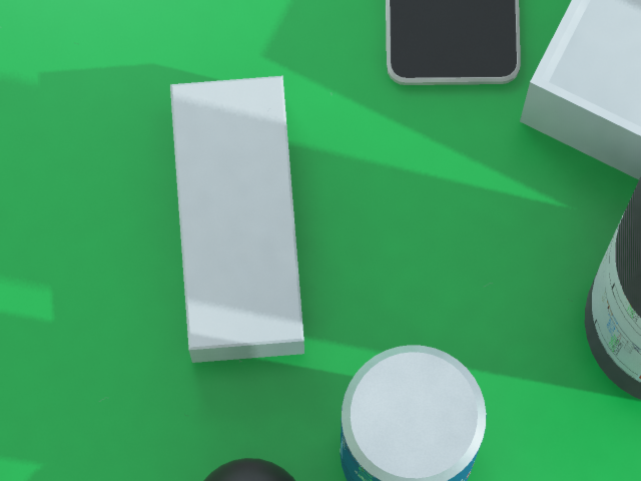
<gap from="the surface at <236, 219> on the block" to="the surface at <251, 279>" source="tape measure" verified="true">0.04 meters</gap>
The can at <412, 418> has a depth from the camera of 1.69 meters.
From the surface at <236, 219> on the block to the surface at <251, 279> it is 0.04 meters.
